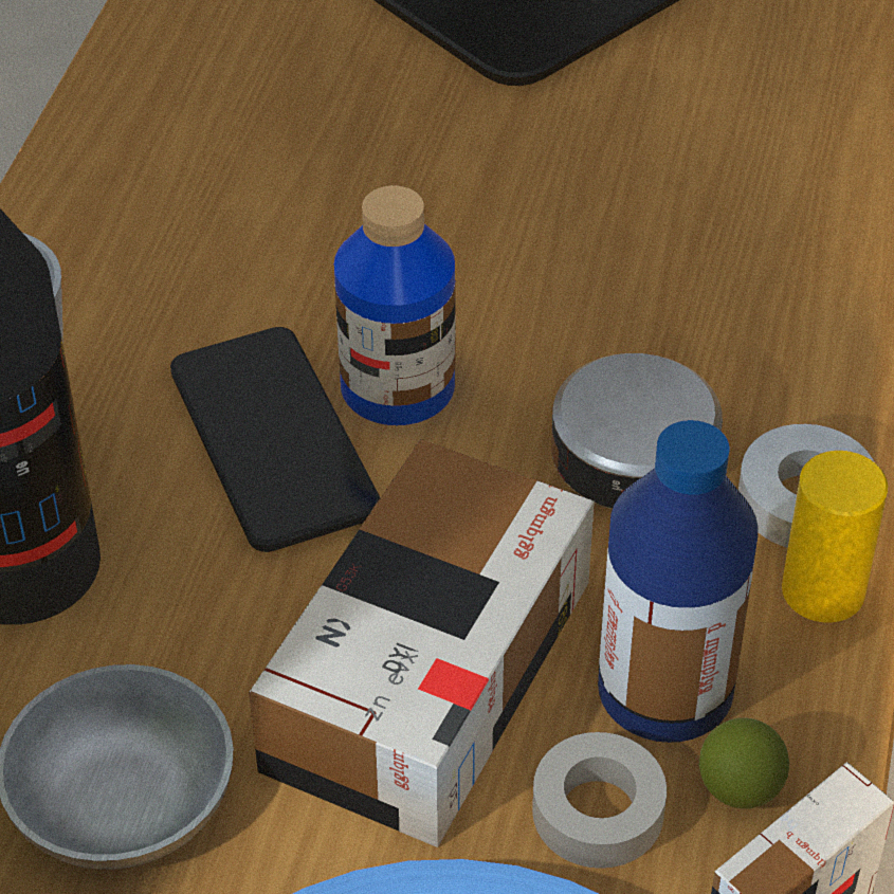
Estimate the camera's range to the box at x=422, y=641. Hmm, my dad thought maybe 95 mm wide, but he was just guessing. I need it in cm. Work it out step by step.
Physical size: about 10.6 cm
Edges: (326, 580), (525, 693)
Size in the image = sqrt((525 - 326)^2 + (693 - 580)^2) = 229 px
Focal length: about 2240 px
Distance from the camera = focal length * physical size / size in the image = 2240 * 10.6 / 229 = 103.7 cm
